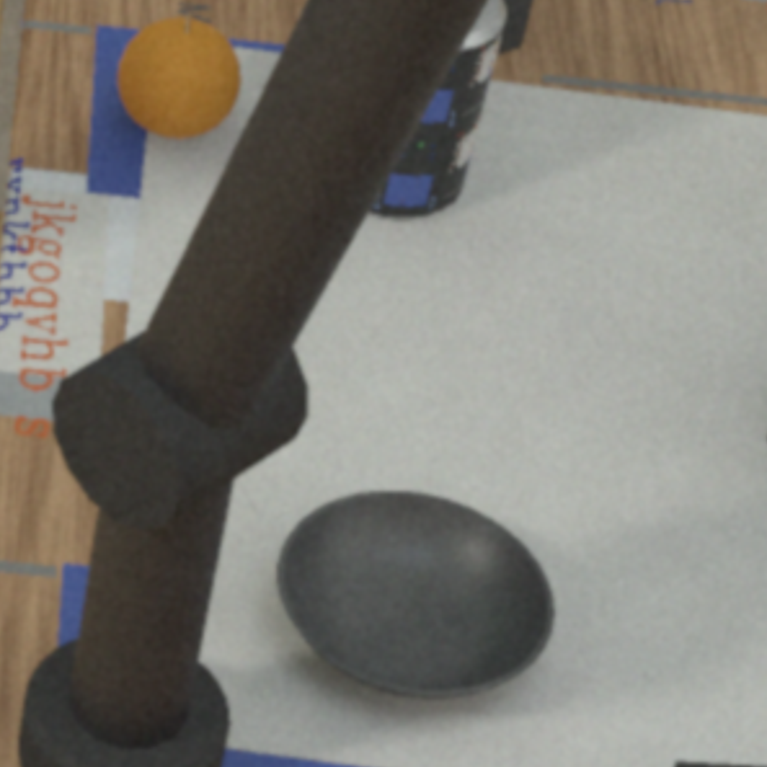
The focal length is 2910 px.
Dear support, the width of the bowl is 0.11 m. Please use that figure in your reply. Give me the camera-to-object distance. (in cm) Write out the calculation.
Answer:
True size = 11.0 cm (given)
Endpoints: (280, 595), (551, 595)
Size in pixels = 551 - 280 = 271 px
Depth = focal length * true size / size in pixels = 2910 * 11.0 / 271 = 118.1 cm
